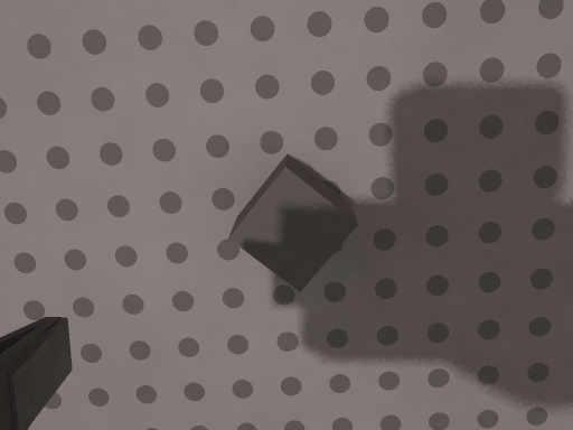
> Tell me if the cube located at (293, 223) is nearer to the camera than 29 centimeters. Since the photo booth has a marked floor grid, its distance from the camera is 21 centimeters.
Yes
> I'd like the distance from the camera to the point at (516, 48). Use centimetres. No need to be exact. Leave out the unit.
23
